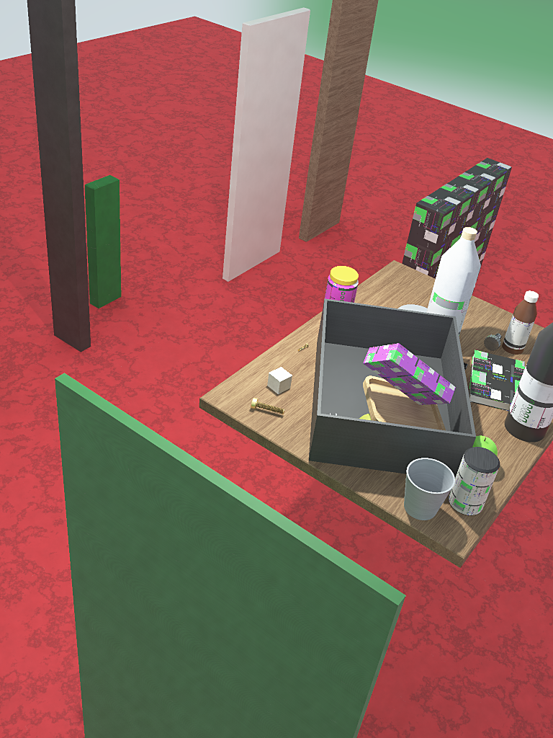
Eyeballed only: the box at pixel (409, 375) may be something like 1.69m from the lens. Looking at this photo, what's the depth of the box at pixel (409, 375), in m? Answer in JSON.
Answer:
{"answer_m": 1.53}
